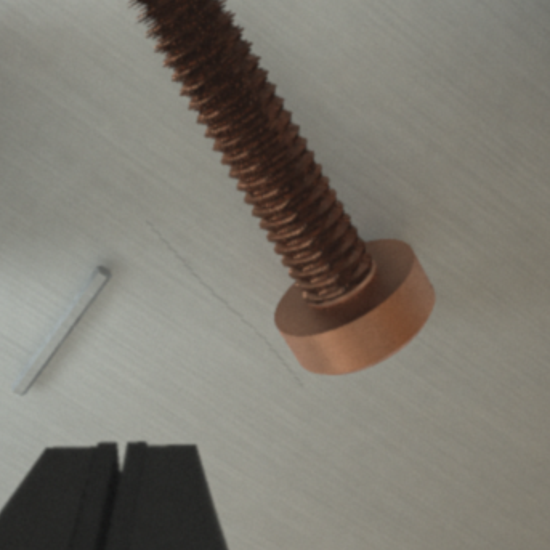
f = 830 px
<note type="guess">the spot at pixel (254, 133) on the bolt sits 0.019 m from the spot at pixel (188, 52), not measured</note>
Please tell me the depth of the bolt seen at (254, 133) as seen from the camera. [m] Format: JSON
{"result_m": 0.142}
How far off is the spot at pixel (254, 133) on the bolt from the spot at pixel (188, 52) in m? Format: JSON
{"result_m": 0.018}
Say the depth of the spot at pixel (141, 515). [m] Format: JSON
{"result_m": 0.085}
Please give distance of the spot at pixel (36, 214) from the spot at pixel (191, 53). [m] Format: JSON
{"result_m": 0.056}
